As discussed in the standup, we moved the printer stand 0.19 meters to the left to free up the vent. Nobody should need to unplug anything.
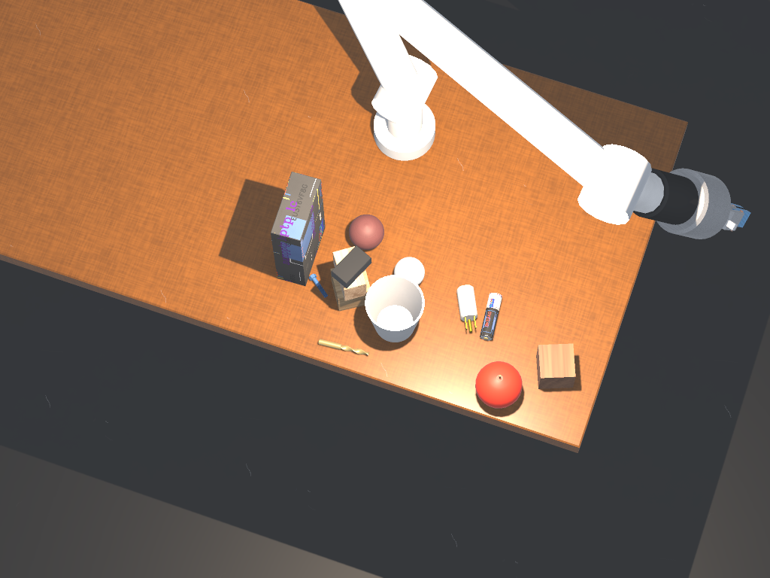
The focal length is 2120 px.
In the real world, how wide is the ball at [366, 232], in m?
0.05 meters
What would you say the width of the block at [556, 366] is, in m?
0.05 meters
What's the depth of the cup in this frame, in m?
2.95 meters
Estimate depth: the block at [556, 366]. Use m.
2.87 meters
